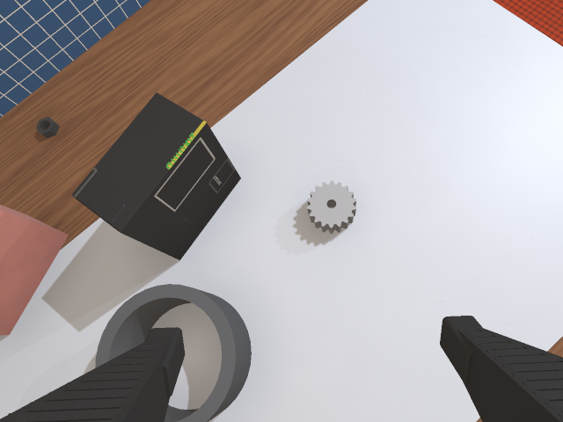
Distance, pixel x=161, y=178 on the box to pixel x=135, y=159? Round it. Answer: ~2 cm
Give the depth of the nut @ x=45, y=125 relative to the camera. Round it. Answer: ~37 cm
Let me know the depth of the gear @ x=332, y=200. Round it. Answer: ~30 cm
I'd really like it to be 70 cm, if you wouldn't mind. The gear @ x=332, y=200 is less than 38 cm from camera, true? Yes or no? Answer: yes
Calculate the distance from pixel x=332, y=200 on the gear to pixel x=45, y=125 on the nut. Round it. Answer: ~29 cm
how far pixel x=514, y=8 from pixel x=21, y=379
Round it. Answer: ~130 cm
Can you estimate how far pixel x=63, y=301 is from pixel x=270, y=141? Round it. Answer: ~22 cm
